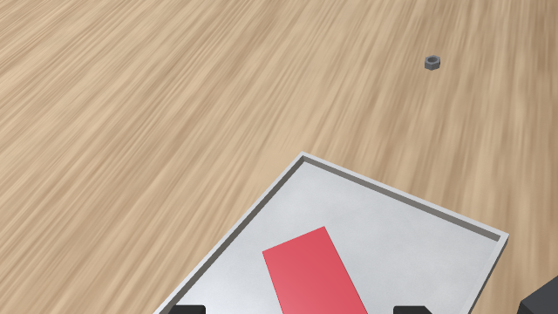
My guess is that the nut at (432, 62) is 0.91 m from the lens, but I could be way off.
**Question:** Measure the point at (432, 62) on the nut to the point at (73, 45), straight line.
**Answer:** 0.489 m

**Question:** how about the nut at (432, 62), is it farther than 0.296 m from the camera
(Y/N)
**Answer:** Y

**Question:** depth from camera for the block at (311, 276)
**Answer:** 0.248 m

